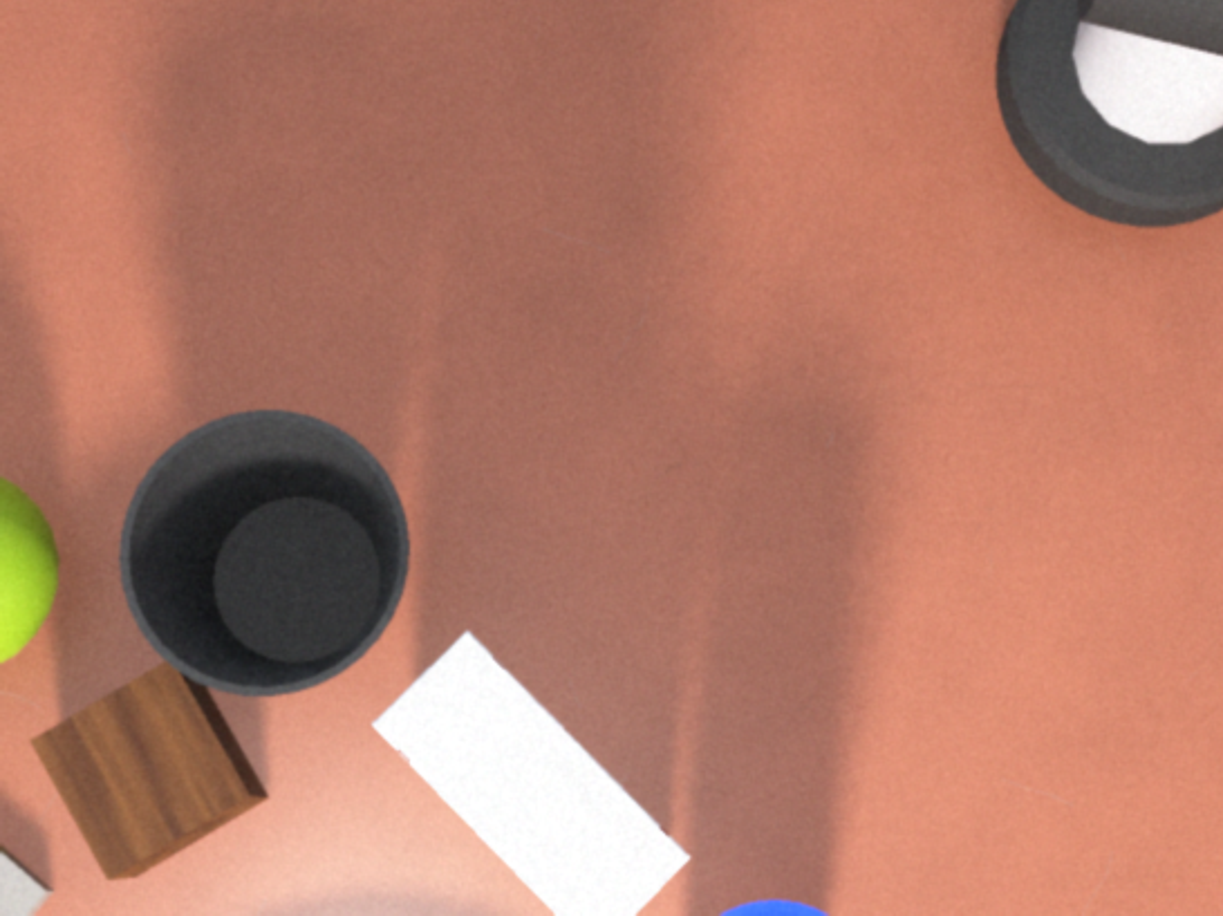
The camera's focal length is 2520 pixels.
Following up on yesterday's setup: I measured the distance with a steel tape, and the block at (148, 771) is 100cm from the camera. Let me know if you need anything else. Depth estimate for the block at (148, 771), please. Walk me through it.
Depth = 100.0 cm, as given
There's nothing to calculate: the depth is 100.0 cm.
